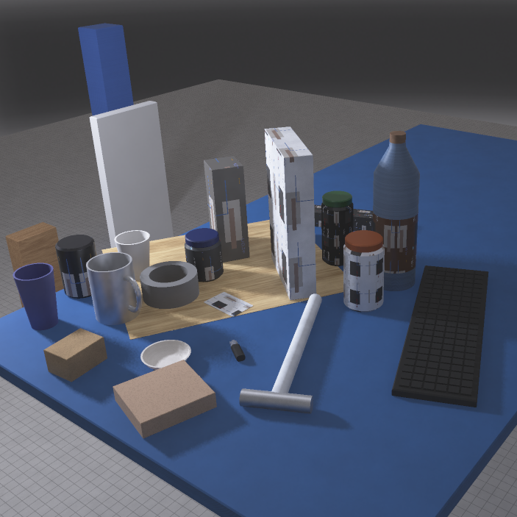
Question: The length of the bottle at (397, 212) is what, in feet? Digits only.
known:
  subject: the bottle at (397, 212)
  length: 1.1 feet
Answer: 1.1

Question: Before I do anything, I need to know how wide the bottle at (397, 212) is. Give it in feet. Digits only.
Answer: 0.3

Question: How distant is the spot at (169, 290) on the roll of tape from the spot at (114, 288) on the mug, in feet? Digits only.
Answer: 0.4

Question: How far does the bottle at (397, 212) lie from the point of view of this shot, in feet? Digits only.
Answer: 4.6

